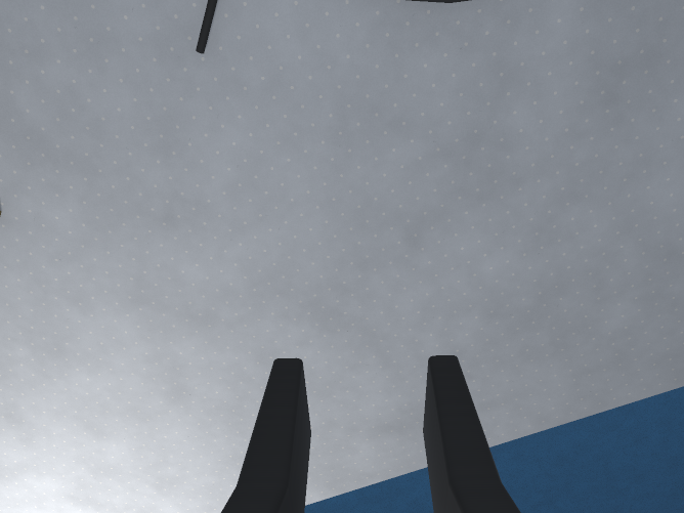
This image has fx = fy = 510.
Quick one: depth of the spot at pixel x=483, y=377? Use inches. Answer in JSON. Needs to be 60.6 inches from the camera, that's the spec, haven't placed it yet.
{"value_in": 18.8}

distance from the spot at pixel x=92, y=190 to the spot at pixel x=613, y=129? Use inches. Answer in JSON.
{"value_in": 15.1}

